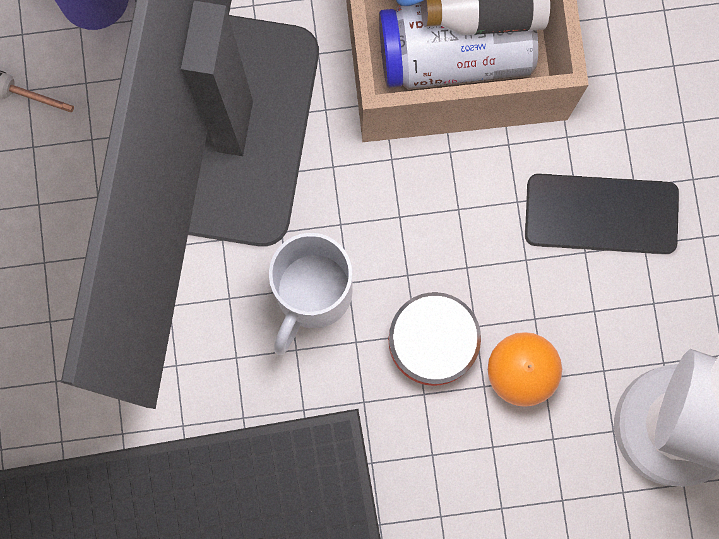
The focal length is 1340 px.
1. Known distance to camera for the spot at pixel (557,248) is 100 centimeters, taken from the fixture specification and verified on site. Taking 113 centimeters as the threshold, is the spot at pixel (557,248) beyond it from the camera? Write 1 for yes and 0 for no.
0
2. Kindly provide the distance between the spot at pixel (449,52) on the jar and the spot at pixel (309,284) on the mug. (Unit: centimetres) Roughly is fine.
20
